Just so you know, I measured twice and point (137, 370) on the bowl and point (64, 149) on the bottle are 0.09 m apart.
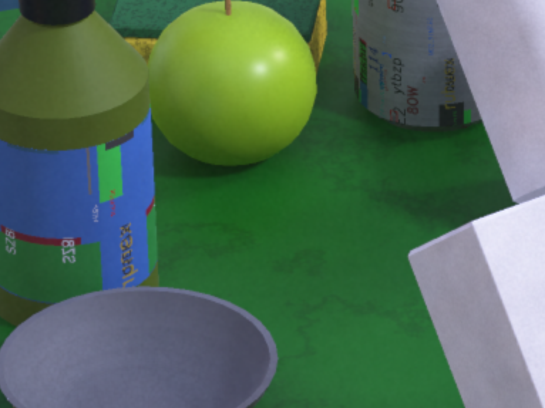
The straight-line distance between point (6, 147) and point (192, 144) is 0.14 m.
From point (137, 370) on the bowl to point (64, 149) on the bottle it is 0.09 m.
